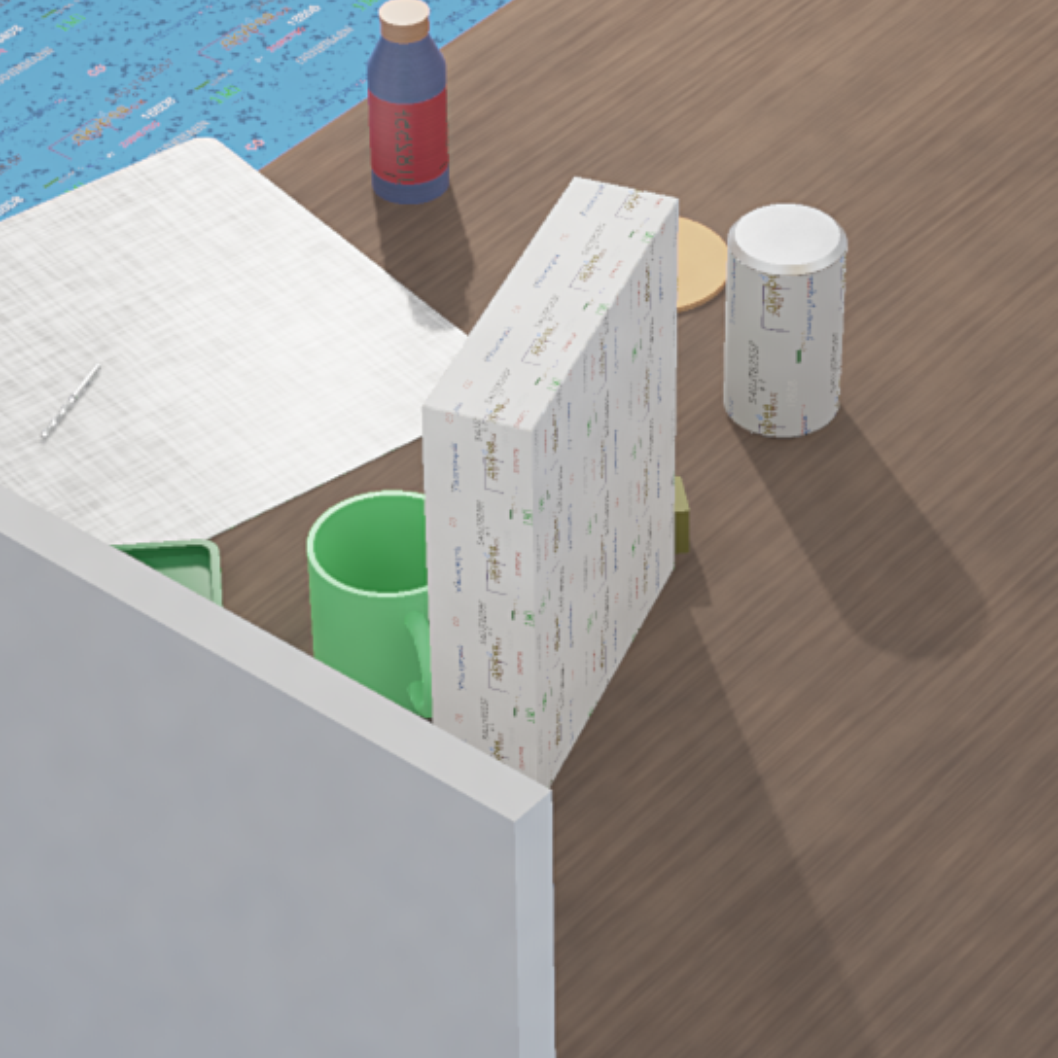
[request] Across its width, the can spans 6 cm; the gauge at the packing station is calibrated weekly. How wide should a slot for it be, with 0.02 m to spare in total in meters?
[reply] 0.08 m
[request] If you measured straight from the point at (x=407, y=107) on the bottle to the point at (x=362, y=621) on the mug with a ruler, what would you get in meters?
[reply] Approximately 0.44 m
